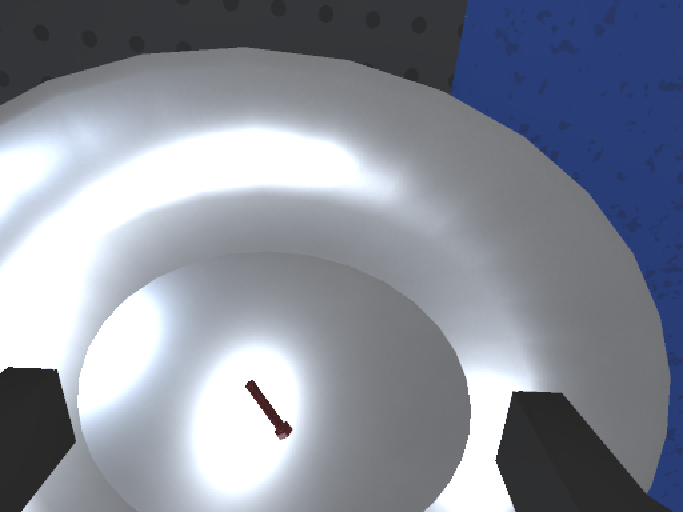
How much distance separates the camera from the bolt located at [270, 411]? 11.6 cm from the camera.
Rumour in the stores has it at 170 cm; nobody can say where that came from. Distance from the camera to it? I'd estimate 11.6 cm.
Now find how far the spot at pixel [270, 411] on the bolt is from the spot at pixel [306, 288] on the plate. My estimate is 3.9 cm.
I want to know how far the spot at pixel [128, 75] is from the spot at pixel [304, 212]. My estimate is 4.3 cm.
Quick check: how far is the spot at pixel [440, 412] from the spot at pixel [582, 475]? approx 5.9 cm
